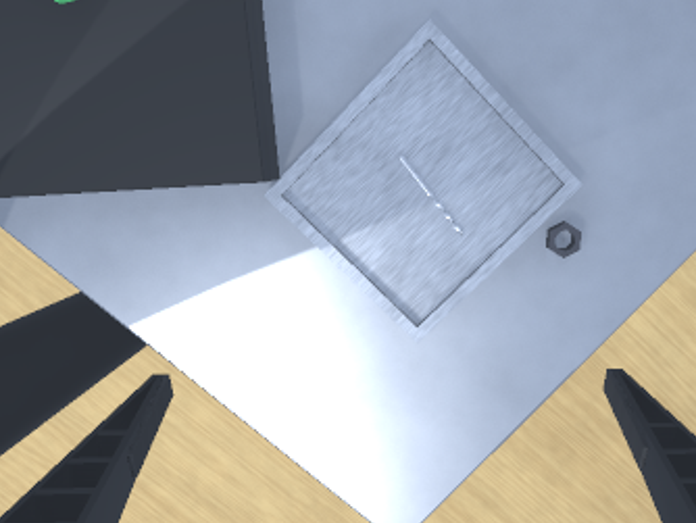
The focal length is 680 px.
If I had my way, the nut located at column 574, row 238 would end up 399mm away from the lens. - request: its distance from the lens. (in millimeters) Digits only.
409
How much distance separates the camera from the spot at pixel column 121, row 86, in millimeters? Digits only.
374
